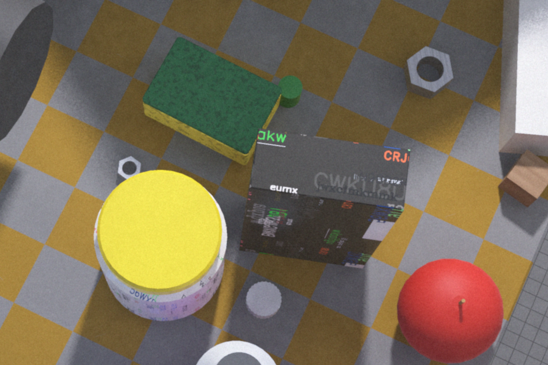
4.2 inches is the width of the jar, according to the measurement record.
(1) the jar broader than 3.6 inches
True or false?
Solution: true
